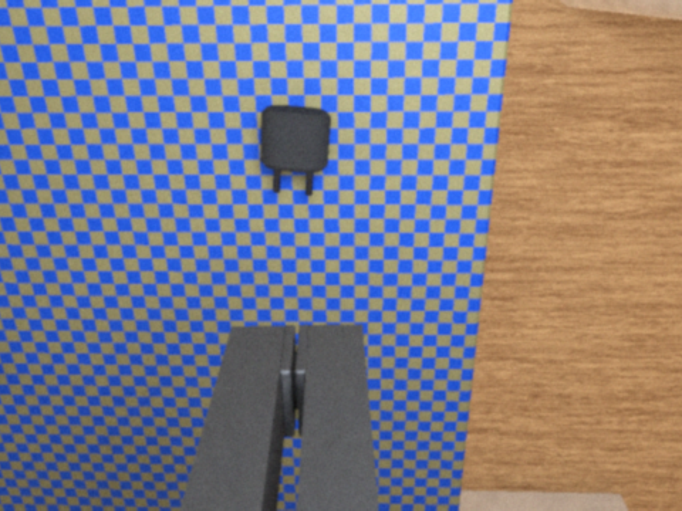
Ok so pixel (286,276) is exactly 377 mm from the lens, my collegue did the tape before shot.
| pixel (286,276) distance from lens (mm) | 377 |
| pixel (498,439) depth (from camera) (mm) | 1637 |
